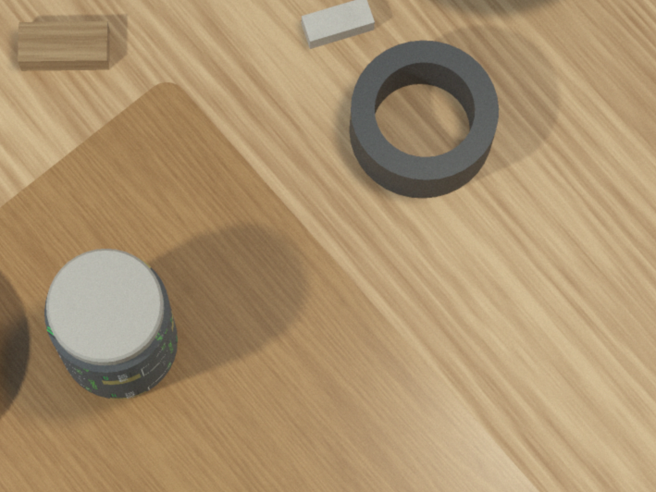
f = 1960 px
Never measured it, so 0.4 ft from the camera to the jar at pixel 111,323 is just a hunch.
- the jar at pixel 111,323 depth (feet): 4.5
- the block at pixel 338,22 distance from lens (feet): 5.1
